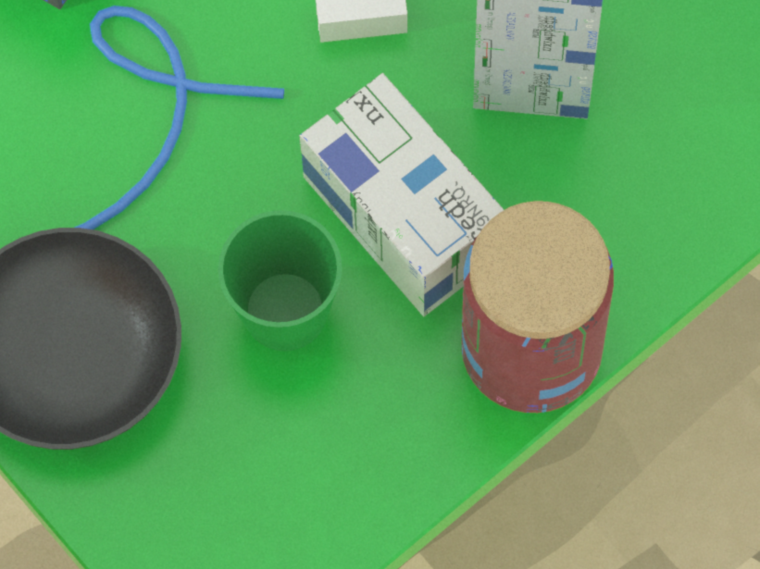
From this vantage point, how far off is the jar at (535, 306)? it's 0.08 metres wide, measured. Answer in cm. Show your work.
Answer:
Physical size = 8.0 cm (given)
Edge pixels: (463, 304), (609, 309)
Apparent size = sqrt((609 - 463)^2 + (309 - 304)^2) = 146 px
Focal length: about 3240 px
Distance from the camera = focal length * physical size / apparent size = 3240 * 8.0 / 146 = 177.5 cm
